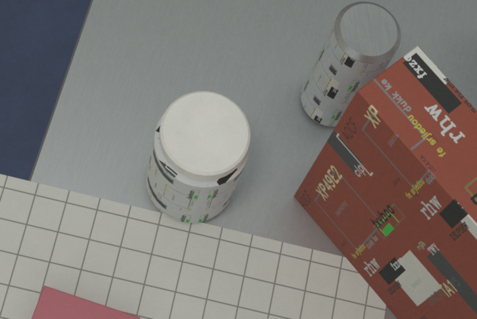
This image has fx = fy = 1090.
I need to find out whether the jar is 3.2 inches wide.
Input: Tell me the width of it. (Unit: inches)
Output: 2.8 inches.
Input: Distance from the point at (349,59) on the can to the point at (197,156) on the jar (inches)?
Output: 5.5 inches.
